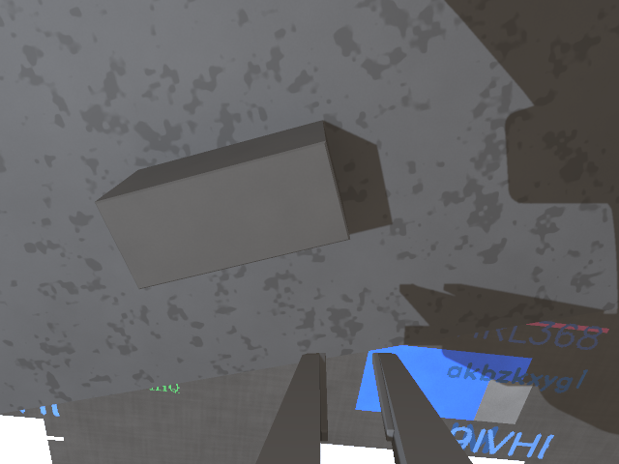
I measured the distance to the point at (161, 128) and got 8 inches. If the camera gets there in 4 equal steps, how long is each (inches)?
2
